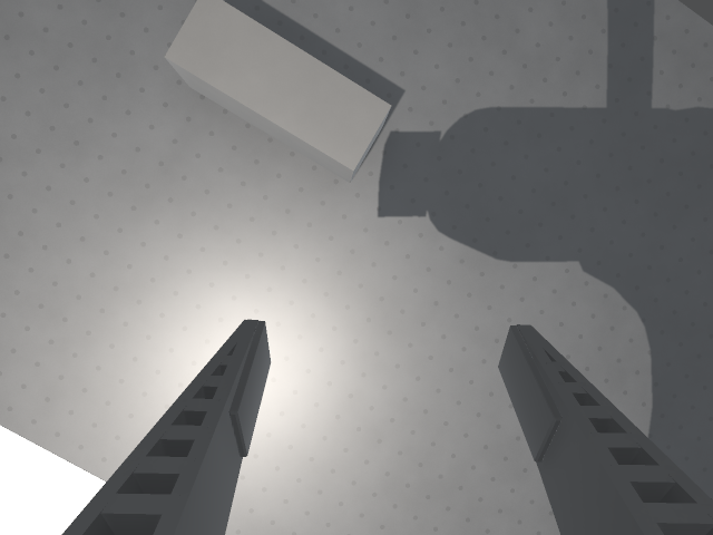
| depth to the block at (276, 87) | 0.251 m |
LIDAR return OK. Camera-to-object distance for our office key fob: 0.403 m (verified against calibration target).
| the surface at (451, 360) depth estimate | 0.313 m |
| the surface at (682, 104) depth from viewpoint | 0.318 m |
